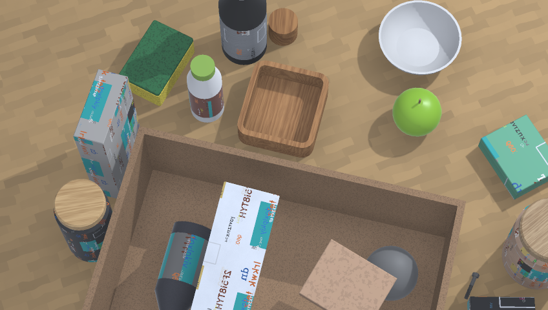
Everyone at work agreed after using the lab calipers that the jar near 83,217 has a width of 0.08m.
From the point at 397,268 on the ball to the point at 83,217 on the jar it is 0.45m.
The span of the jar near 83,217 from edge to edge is 0.08m.
